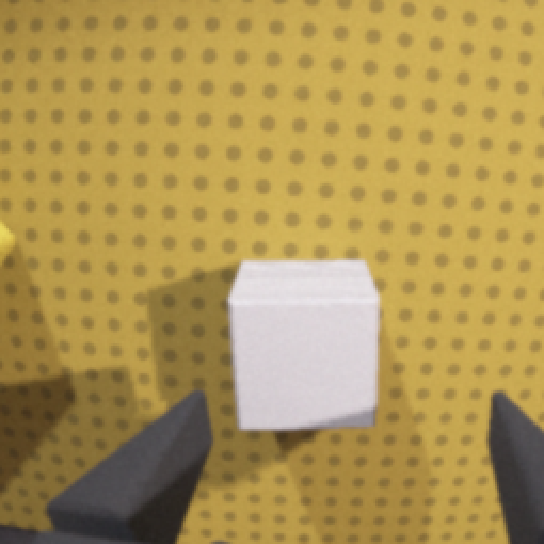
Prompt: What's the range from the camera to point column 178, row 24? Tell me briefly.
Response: Roughly 6.2 inches from the viewpoint.

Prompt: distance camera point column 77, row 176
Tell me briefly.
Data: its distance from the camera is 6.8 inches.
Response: From what you told me, 6.8 inches.

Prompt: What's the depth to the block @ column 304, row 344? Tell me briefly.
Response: The camera is 5.7 inches from the block @ column 304, row 344.

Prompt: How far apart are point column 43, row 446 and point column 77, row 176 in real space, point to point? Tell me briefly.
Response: 3.9 inches

